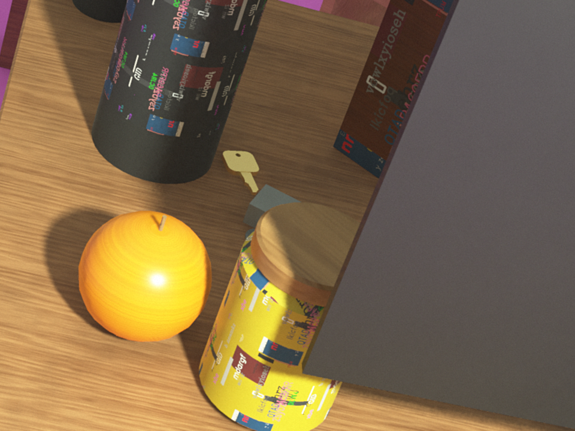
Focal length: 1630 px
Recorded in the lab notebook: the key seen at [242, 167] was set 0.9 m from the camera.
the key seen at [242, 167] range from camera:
0.9 m
